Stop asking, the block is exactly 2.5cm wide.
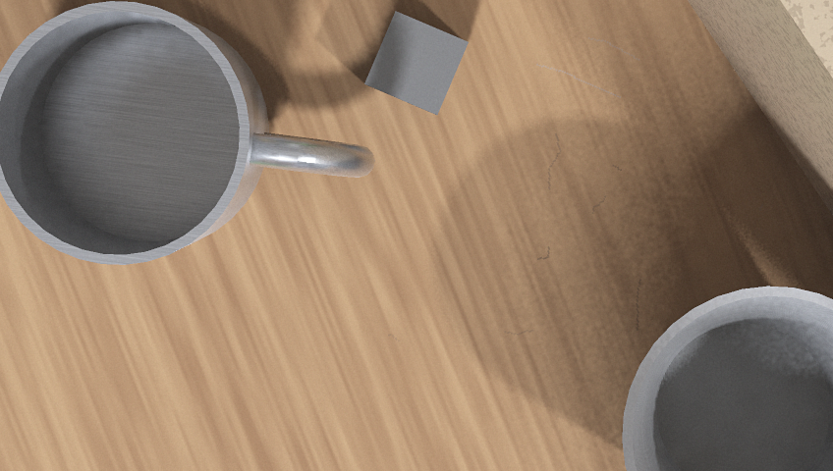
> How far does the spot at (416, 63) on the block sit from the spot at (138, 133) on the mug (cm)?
9.7cm
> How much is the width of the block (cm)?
2.5cm
